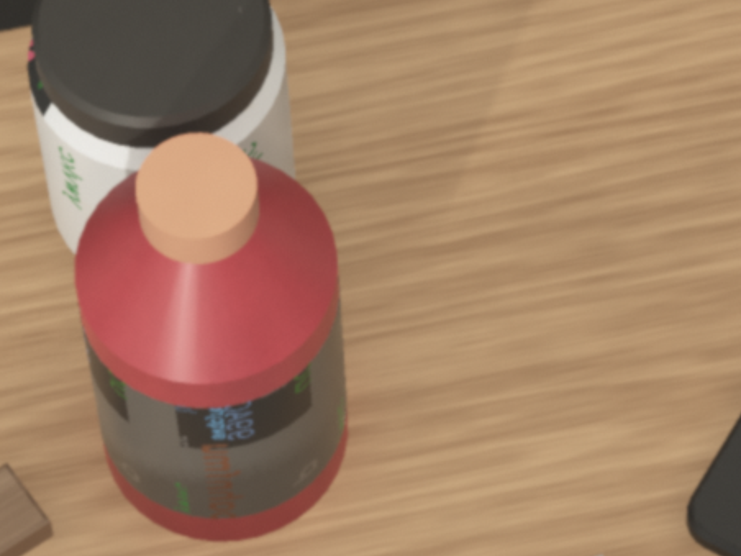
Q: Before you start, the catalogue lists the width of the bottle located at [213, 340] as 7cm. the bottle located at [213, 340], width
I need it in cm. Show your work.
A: True span = 7.0 cm (given)
No estimate is needed, so the answer is 7.0 cm.
